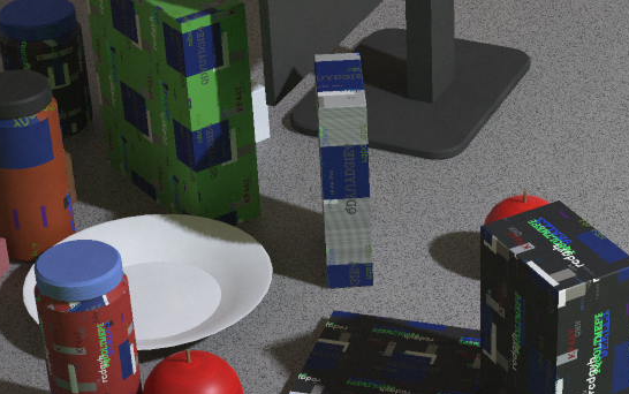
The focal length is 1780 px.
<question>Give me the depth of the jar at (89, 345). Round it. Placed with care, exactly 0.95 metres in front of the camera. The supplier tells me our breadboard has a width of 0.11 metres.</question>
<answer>0.95 metres</answer>
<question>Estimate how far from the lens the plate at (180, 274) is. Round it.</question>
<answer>about 1.14 metres</answer>
